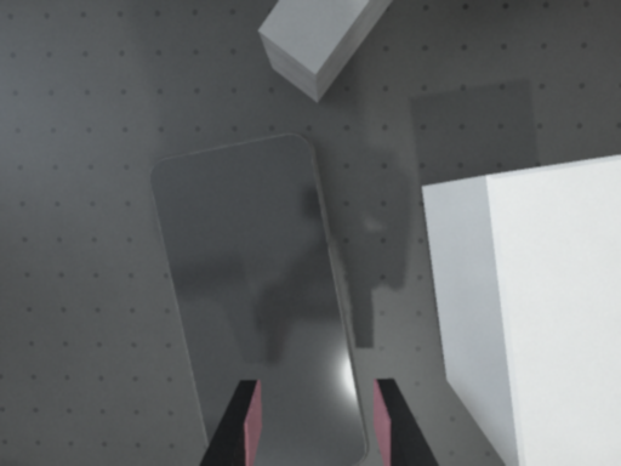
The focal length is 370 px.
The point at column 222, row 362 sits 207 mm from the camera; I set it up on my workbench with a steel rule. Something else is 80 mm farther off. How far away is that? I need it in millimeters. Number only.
287

